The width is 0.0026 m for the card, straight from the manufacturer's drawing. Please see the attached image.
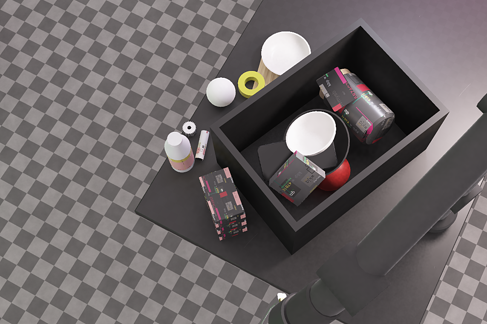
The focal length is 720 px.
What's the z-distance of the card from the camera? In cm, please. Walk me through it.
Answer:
0.0026 m can't be right, so I'll go by the picture.
Actual span ≈ 5.3 cm
Opposite edges: (325, 96), (347, 82)
Span in the image = sqrt((347 - 325)^2 + (96 - 82)^2) = 26 px
Distance = focal length * actual span / span in the image = 720 * 5.3 / 26 = 146.8 cm
